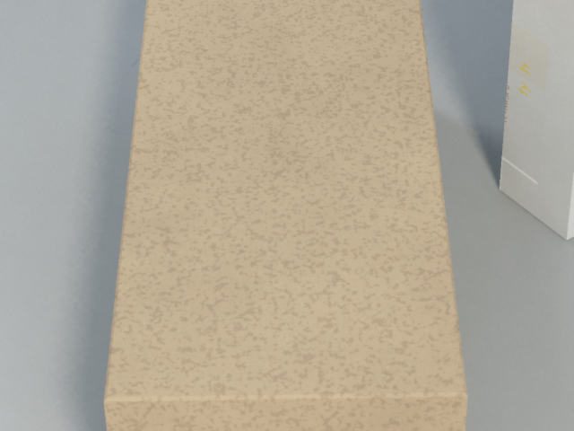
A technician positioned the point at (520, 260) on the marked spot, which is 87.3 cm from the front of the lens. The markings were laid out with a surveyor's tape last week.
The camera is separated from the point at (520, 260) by 87.3 cm.
